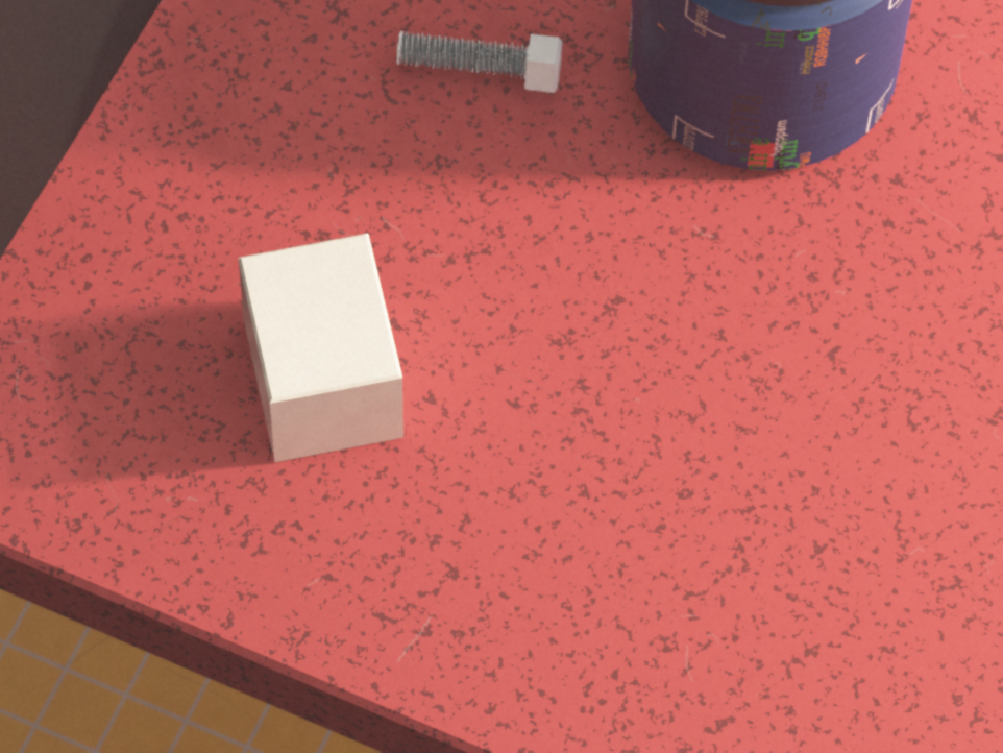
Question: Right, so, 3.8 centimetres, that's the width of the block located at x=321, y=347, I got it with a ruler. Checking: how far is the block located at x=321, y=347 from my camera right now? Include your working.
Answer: Real size = 3.8 cm, as given
Endpoints: (253, 361), (391, 333)
Apparent size = √((391 − 253)² + (361 − 333)²) = 141 px
Focal length ≈ 4030 px
Depth = focal length × real size ÷ apparent size = 4030 × 3.8 ÷ 141 = 108.6 cm
